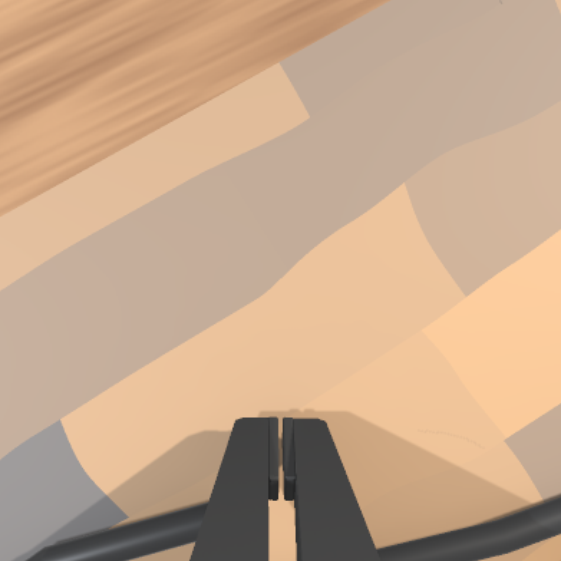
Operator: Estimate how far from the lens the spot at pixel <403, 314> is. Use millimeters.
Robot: 141 millimeters
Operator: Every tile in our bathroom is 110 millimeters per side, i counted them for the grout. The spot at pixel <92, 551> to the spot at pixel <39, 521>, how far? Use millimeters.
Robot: 15 millimeters
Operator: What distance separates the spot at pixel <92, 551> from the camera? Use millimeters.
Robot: 125 millimeters
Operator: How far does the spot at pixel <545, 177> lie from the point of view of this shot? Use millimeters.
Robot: 147 millimeters
